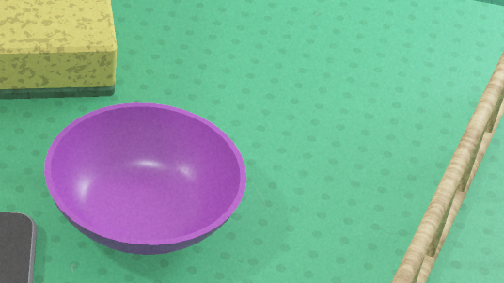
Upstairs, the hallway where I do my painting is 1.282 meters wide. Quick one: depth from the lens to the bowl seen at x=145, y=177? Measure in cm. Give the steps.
Actual size ≈ 9.6 cm
Edge pixels: (45, 178), (245, 178)
Apparent size = 245 - 45 = 200 px
Focal length ≈ 1270 px
Distance from the camera = focal length · actual size / apparent size = 1270 · 9.6 / 200 = 61.0 cm
